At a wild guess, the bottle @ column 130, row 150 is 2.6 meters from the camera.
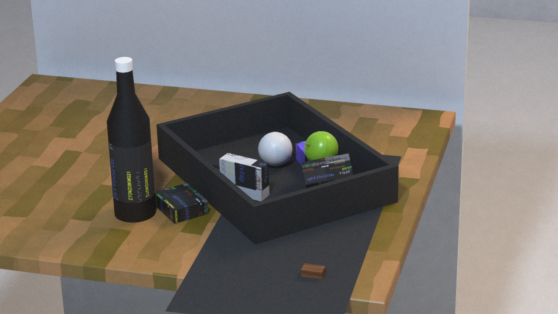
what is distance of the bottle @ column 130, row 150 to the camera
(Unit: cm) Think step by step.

True size ≈ 7.5 cm
Edges: (108, 141), (150, 138)
Size in the image = √((150 − 108)² + (141 − 138)²) = 42 px
Focal length ≈ 1360 px
Distance = focal length × true size / size in the image = 1360 × 7.5 / 42 = 242.9 cm
